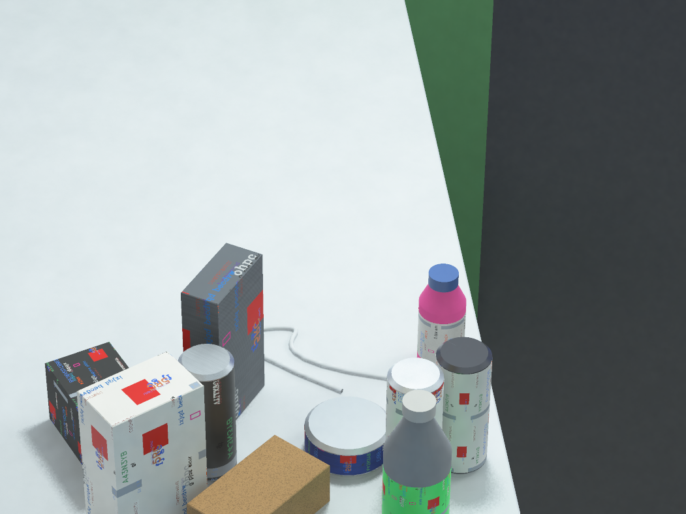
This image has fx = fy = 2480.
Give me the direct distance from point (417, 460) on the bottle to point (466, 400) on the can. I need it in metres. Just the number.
0.15

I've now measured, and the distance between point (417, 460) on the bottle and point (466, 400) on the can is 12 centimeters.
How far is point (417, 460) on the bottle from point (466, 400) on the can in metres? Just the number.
0.12

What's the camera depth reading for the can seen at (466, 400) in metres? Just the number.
1.89

